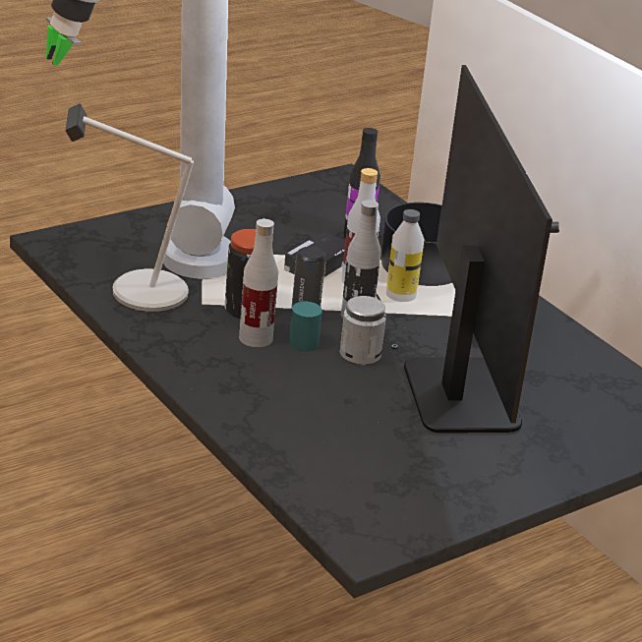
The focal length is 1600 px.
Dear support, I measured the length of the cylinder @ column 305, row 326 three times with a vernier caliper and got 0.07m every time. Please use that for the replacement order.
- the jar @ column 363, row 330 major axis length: 0.1m.
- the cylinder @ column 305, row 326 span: 0.07m.
